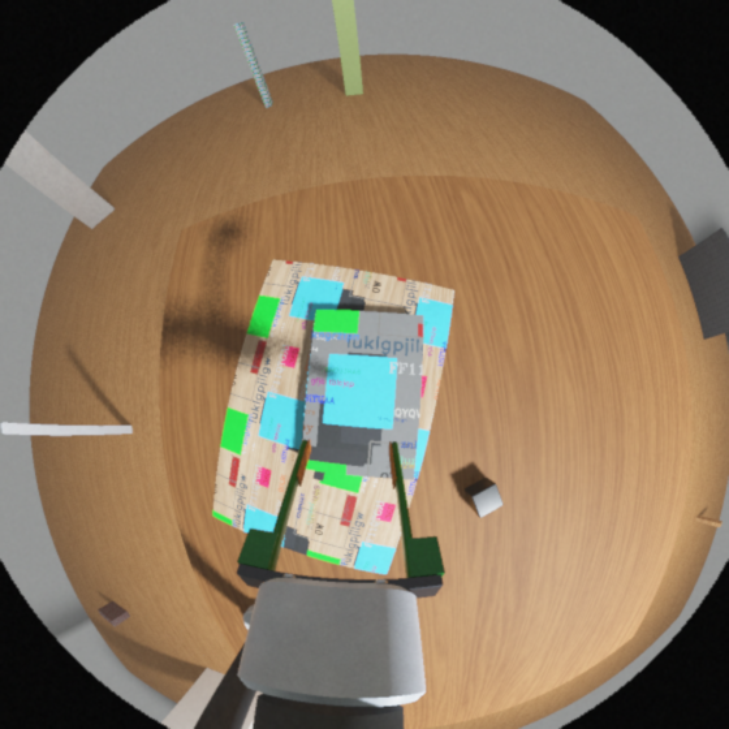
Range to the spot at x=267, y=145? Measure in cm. about 125.7 cm
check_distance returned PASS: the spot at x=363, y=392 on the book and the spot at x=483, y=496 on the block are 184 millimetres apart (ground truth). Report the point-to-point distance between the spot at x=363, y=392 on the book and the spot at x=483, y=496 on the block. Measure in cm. 18.4 cm
